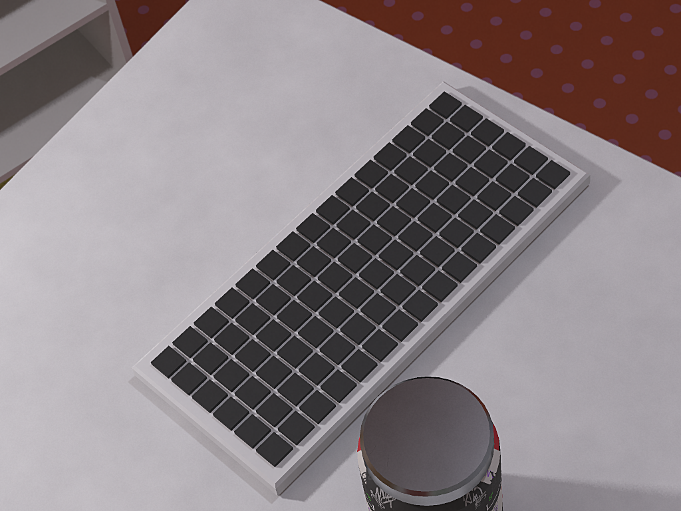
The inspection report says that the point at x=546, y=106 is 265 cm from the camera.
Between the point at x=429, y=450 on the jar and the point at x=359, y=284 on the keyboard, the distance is 25.6 cm.
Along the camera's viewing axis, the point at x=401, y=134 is 134.1 cm out.
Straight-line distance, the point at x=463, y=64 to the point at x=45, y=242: 148.6 cm.
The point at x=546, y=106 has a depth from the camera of 265 cm.
